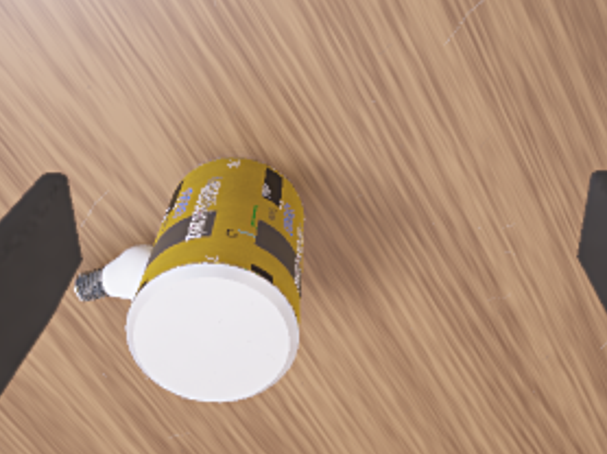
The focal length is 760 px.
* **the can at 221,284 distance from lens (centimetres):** 31.5
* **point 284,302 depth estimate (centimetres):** 32.3
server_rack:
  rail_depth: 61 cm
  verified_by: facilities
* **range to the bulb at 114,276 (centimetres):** 41.8
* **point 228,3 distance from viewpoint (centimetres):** 36.5
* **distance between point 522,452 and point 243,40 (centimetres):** 33
